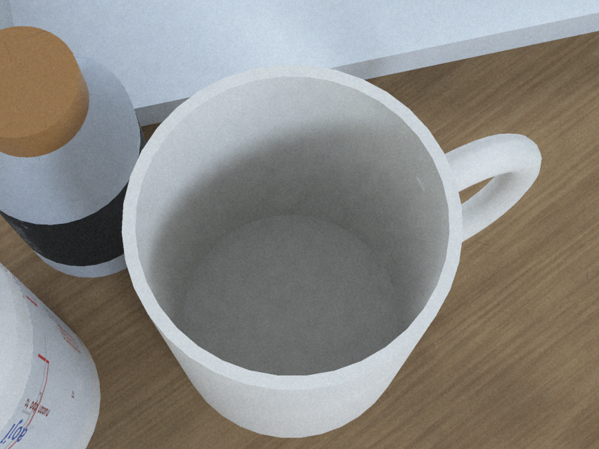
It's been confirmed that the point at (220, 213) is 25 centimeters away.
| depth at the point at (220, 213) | 25 centimeters |
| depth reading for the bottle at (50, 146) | 20.1 centimeters |
